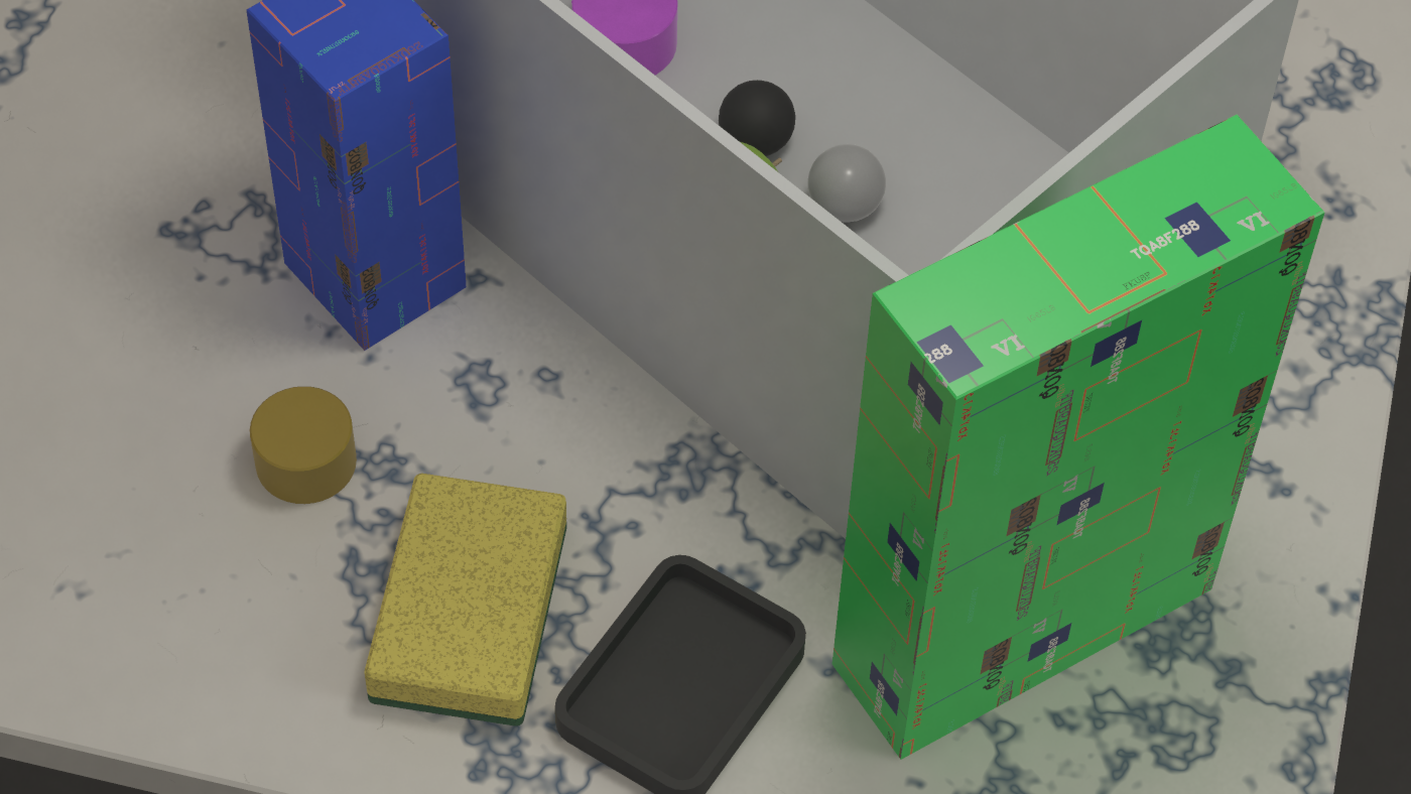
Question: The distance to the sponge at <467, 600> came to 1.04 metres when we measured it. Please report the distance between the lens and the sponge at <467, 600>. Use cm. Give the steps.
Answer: Depth = 104.0 cm (your figure)
No estimate is needed, so the answer is 104.0 cm.
